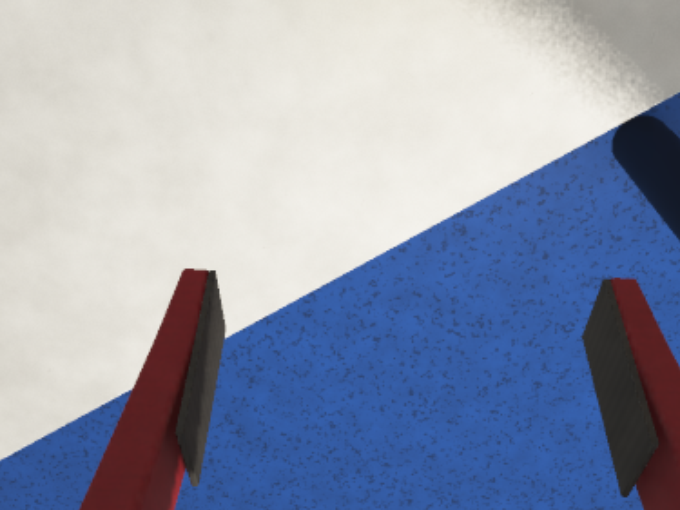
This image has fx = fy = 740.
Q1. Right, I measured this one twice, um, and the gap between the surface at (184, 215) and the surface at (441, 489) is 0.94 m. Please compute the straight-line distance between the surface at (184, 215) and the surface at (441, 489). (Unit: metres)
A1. I get 0.94 m.

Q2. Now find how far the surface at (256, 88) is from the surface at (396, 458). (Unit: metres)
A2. Straight line: 0.922 m.

